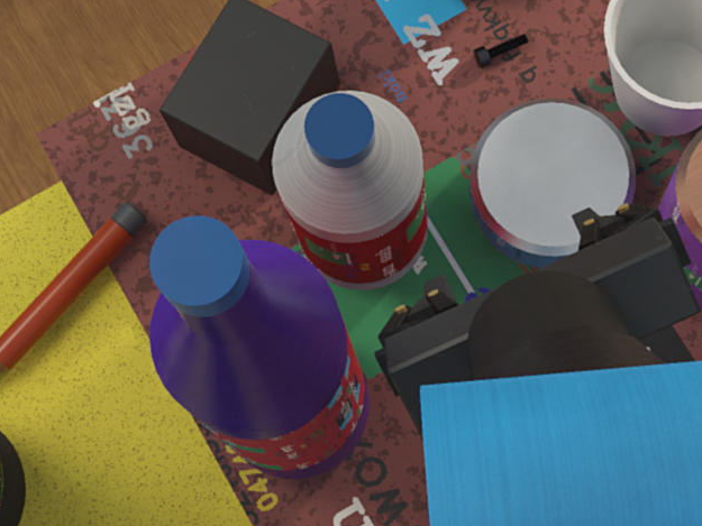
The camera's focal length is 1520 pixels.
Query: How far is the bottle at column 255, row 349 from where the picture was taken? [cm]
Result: Approximately 55.6 cm
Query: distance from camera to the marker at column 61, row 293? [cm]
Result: Approximately 79.1 cm
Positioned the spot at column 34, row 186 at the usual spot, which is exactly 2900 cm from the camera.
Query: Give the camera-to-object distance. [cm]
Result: Roughly 175.2 cm. The 2900 cm figure must have the wrong number or unit.
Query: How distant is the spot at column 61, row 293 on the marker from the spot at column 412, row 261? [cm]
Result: Approximately 18.2 cm
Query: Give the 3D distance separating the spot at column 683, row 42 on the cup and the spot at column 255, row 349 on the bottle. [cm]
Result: Approximately 36.7 cm
